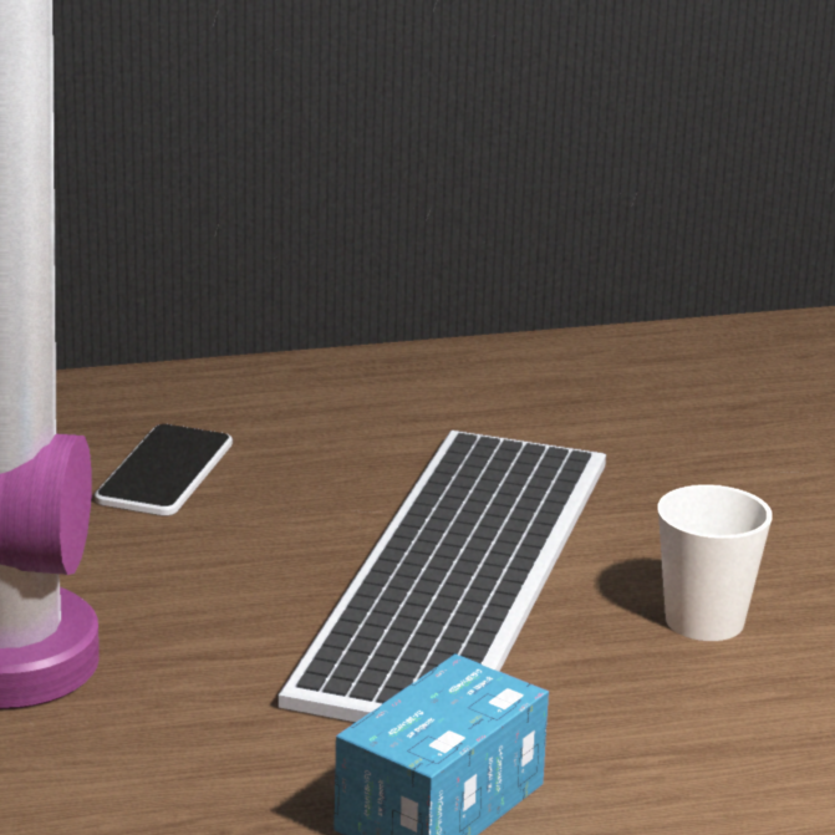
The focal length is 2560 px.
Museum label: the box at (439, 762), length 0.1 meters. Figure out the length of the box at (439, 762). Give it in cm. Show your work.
True size ≈ 10.0 cm (your figure)
So the length is 10.0 cm.
